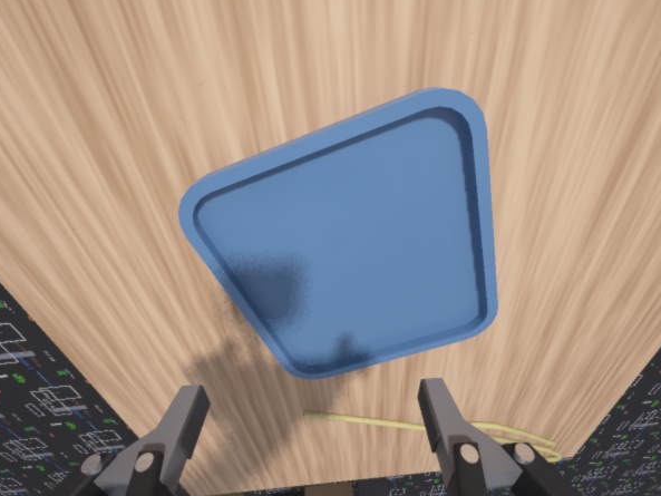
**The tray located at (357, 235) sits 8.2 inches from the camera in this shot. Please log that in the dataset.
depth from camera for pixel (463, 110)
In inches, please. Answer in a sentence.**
The camera is separated from pixel (463, 110) by 6.2 inches.

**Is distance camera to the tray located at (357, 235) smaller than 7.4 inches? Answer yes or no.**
No.

